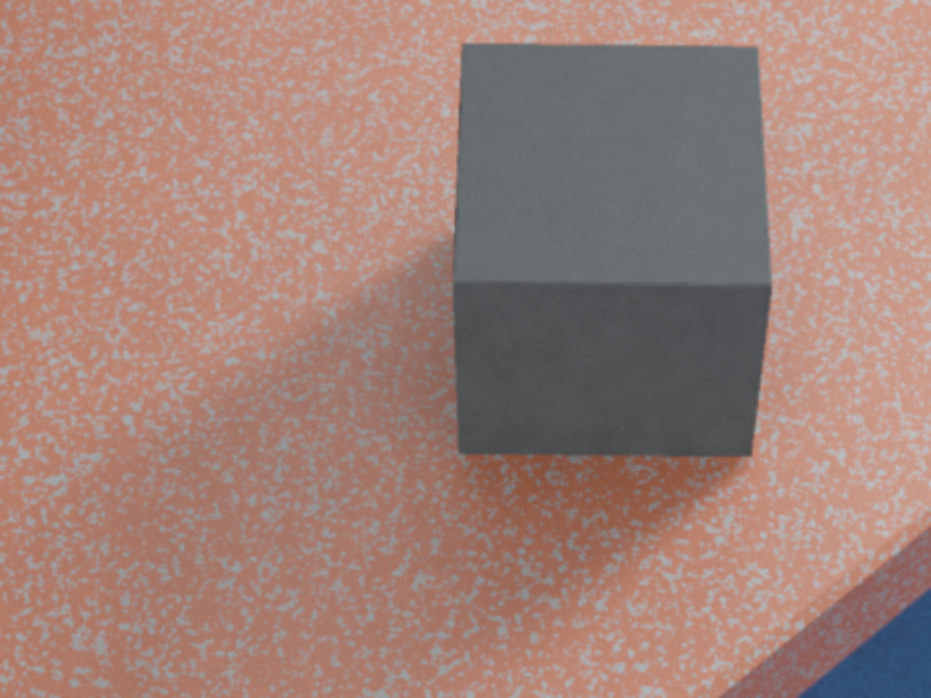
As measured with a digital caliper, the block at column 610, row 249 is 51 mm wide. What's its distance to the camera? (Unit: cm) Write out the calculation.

Physical size ≈ 5.1 cm (as stated)
Edges: (453, 249), (769, 249)
Apparent size = 769 - 453 = 316 px
Focal length ≈ 2660 px
Depth = focal length * physical size / apparent size = 2660 * 5.1 / 316 = 42.9 cm
